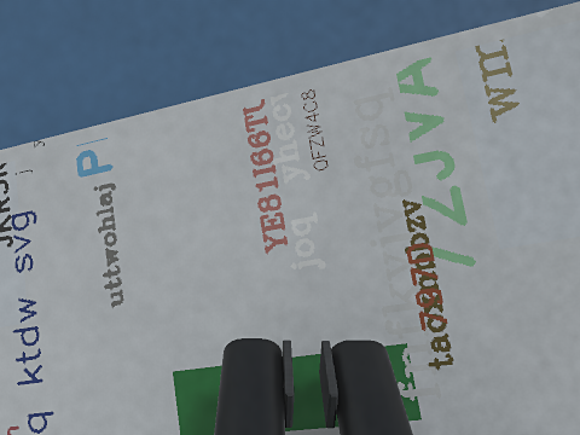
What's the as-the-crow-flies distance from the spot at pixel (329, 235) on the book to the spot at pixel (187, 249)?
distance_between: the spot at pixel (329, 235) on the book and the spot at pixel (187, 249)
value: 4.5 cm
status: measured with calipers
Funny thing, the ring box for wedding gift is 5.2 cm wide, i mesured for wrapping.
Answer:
4.5 cm
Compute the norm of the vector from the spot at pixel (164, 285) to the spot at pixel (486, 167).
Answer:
10.2 cm
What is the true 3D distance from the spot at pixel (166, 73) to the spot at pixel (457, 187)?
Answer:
11 cm
